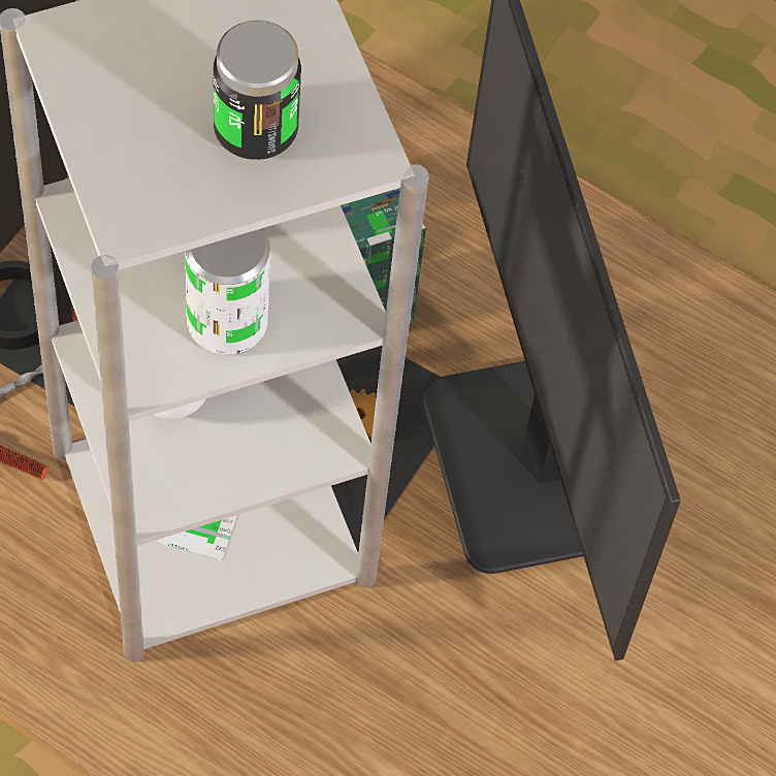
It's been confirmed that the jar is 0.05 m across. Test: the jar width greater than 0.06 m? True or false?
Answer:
False
